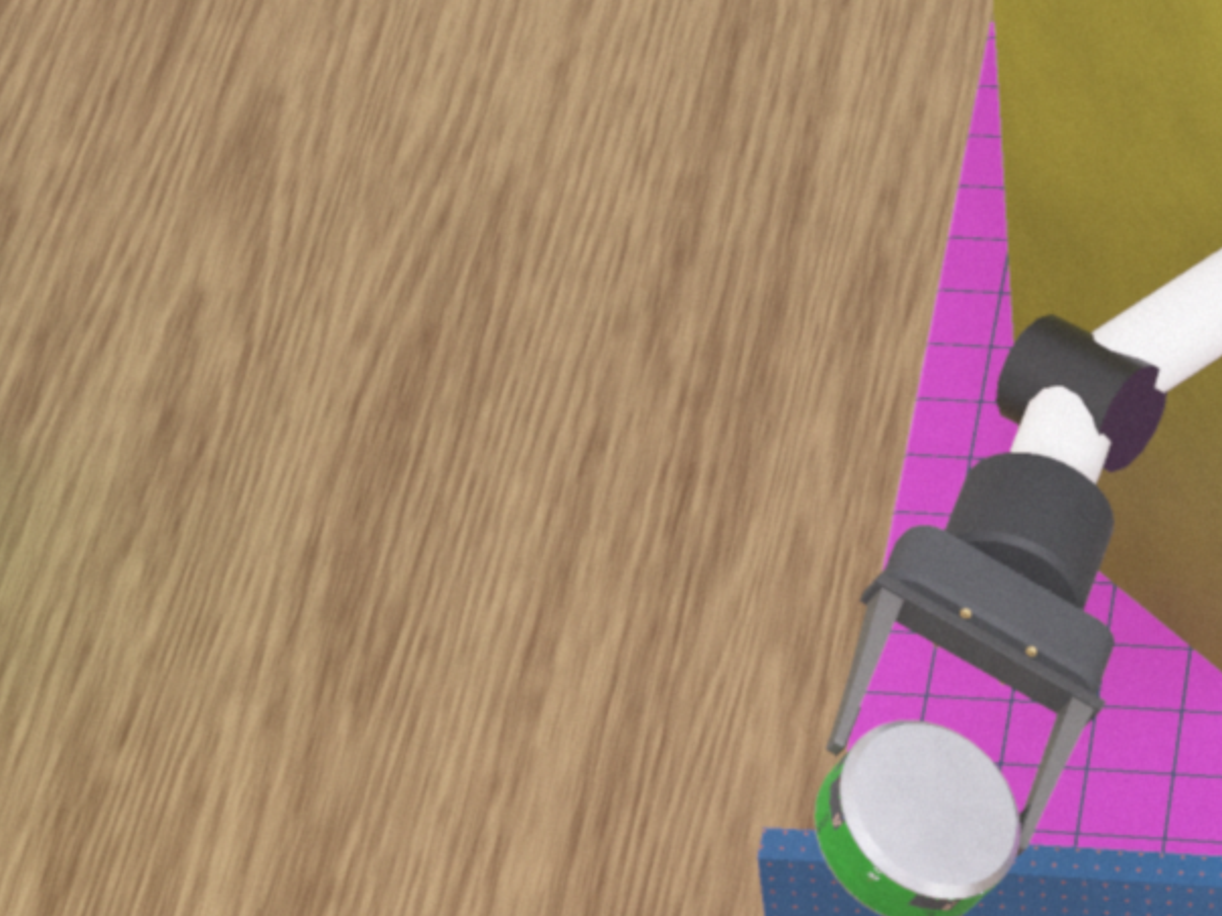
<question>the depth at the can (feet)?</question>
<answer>Roughly 7.1 ft</answer>
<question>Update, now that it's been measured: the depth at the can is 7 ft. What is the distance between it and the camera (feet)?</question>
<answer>7 ft</answer>
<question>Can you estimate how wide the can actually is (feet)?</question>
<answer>Roughly 0.3 ft</answer>
